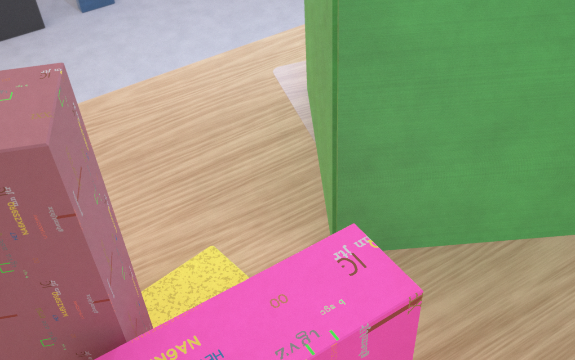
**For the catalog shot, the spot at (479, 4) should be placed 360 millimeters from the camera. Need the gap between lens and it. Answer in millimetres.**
415

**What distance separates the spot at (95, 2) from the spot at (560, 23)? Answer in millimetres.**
2218

